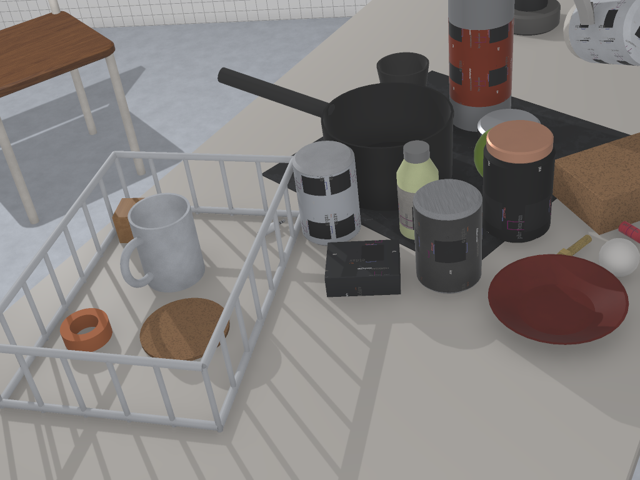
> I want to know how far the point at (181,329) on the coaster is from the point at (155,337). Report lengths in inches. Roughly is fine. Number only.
1
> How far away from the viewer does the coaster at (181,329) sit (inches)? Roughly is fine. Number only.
38
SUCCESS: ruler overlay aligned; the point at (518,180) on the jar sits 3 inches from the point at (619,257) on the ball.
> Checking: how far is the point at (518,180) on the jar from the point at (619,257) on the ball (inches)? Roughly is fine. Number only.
3
